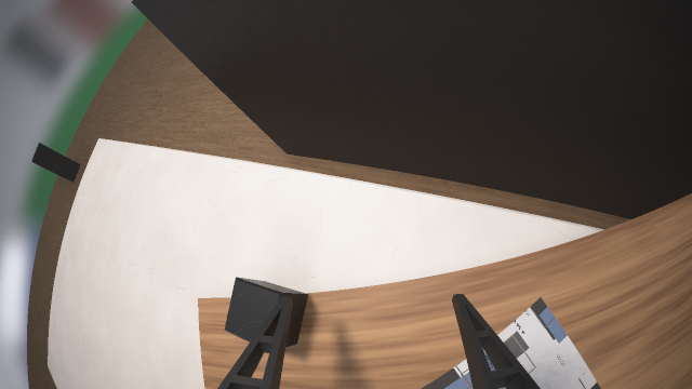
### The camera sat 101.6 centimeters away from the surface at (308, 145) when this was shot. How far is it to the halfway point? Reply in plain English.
That comes to 50.8 centimeters.

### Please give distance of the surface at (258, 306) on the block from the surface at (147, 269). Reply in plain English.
I get 20 centimeters.

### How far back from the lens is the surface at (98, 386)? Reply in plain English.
23.3 centimeters from the camera.

